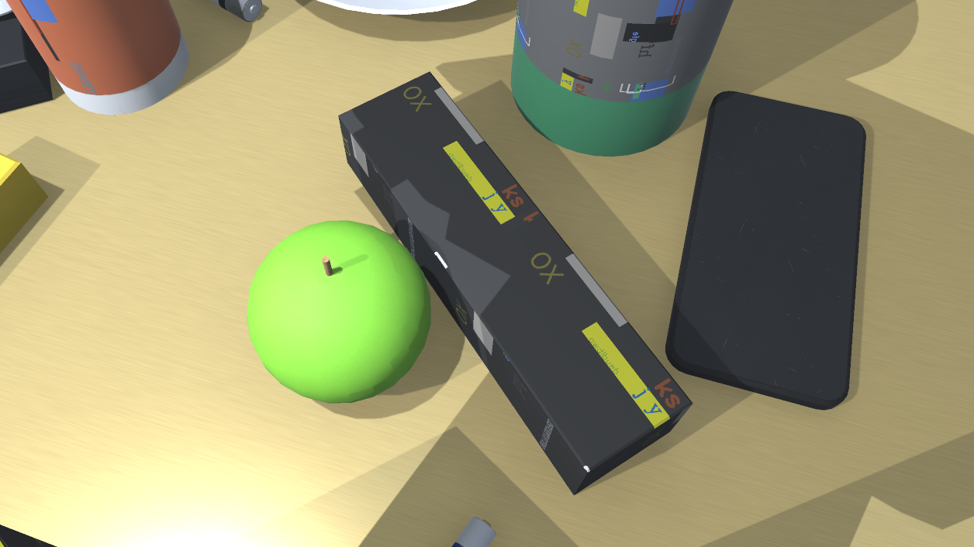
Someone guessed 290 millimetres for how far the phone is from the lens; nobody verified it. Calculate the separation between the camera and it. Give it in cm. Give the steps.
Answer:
Actual span ~ 7.0 cm
Edge pixels: (686, 233), (857, 265)
Span in the image = sqrt((857 - 686)**2 + (265 - 233)**2) = 174 px
Focal length ~ 830 px
Depth = focal length * actual span / span in the image = 830 * 7.0 / 174 = 33.4 cm
